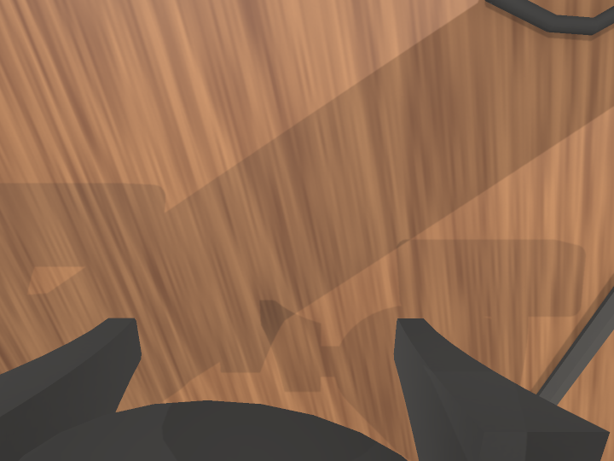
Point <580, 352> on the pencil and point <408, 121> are 5.3 in apart.
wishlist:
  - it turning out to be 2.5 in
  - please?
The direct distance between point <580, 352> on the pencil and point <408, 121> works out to 5.3 in.
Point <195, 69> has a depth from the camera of 5.9 in.
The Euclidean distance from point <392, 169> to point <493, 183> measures 1.7 in.
